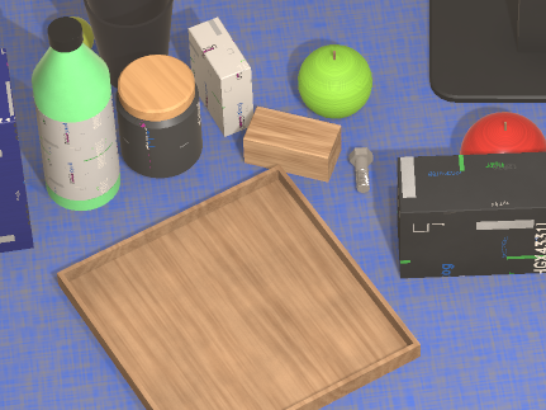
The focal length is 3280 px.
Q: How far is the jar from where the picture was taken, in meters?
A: Around 2.91 m.
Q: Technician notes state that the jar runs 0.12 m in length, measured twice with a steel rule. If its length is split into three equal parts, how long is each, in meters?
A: 0.04 m.
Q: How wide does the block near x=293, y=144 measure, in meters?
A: Around 0.06 m.
